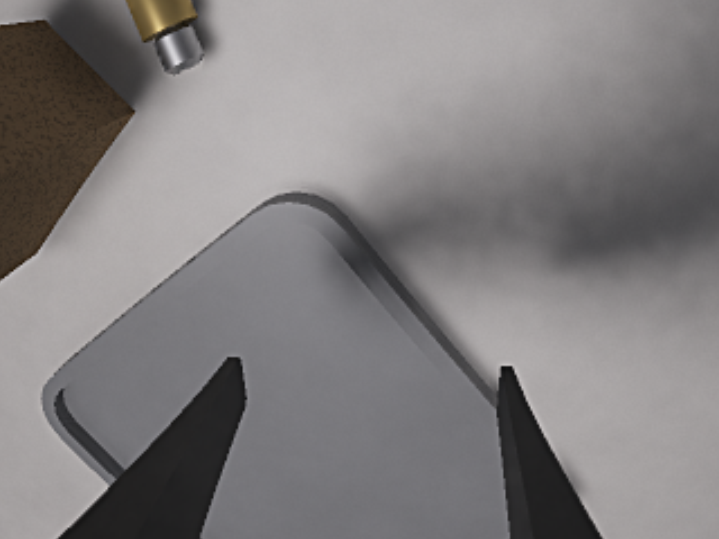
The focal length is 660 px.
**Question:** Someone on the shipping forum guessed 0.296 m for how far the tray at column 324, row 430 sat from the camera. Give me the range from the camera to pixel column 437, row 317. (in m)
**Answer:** 0.237 m.

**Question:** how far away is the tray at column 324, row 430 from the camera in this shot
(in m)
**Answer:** 0.26 m.

